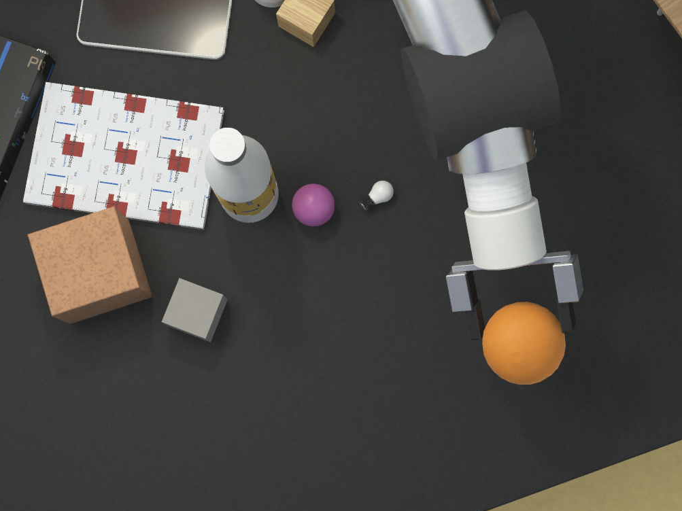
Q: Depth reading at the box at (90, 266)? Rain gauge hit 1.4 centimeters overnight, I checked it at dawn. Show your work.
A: Actual size ~ 9.8 cm
Edge pixels: (42, 281), (137, 250)
Apparent size = sqrt((137 - 42)**2 + (281 - 250)**2) = 100 px
Focal length ~ 1390 px
Depth = focal length * actual size / apparent size = 1390 * 9.8 / 100 = 136.2 cm
